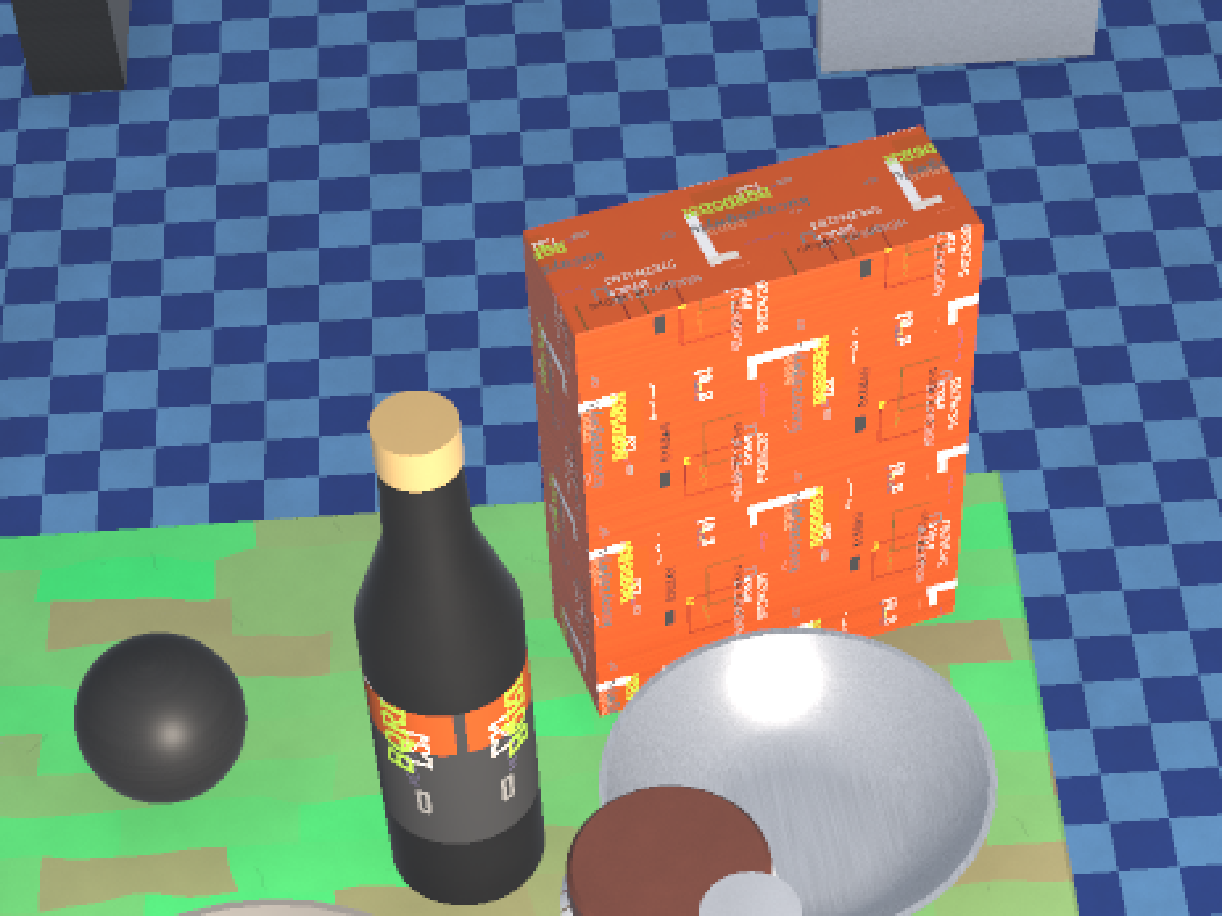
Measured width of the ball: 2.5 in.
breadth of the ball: 2.5 in
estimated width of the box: 6.4 in
